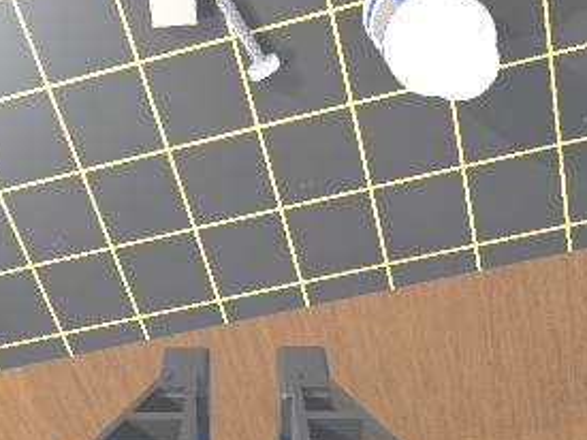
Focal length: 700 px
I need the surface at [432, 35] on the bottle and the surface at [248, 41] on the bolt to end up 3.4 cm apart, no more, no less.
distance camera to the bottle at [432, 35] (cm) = 30.4
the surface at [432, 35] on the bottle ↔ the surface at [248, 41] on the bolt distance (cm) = 12.3
